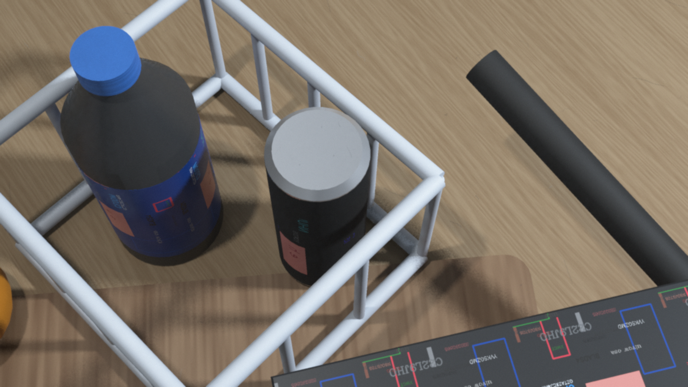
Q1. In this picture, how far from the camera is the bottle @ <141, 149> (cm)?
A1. 45.1 cm

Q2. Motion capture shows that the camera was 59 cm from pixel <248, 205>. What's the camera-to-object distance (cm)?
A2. 59 cm

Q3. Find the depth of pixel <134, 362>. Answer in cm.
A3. 42.9 cm

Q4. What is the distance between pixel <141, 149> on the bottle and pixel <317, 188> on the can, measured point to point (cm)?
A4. 8.8 cm

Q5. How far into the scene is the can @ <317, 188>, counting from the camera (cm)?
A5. 44.6 cm

